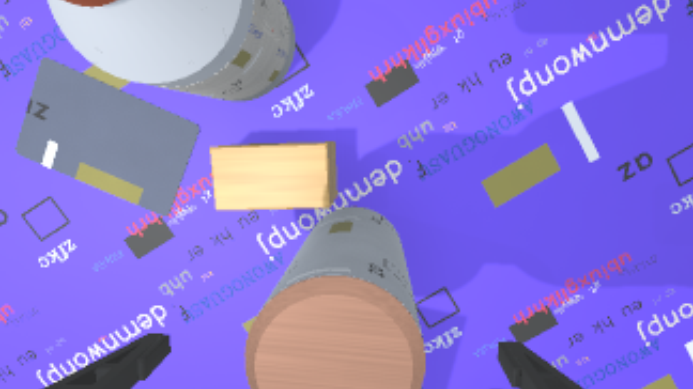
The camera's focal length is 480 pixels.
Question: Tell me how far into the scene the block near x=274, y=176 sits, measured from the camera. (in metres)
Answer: 0.218

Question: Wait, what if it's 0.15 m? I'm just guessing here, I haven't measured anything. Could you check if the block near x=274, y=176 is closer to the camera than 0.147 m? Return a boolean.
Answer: false

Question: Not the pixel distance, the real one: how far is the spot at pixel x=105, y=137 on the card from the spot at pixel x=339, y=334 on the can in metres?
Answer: 0.195

